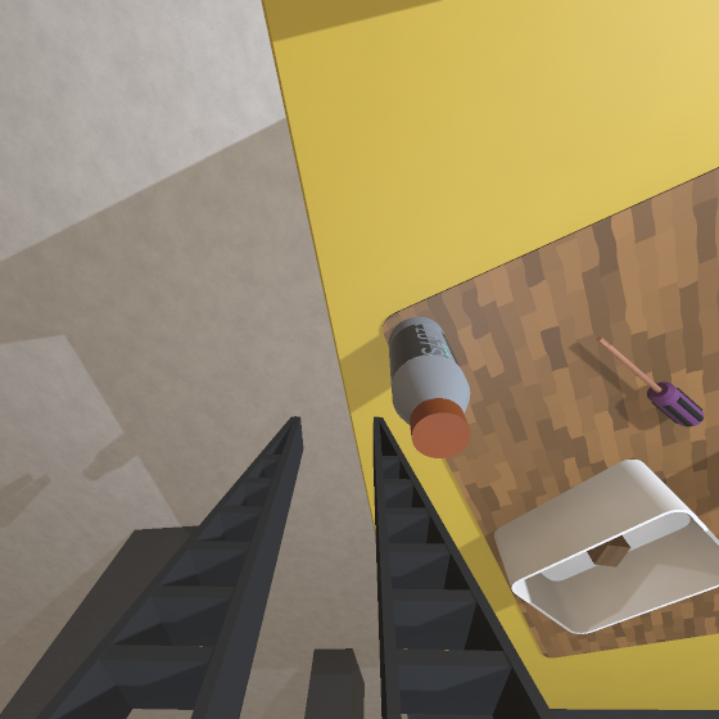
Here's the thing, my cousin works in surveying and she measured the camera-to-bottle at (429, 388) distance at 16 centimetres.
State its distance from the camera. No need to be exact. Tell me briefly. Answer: 16 centimetres, going by the figure you gave.
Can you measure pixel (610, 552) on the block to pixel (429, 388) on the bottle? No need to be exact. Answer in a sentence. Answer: I get 29 centimetres.
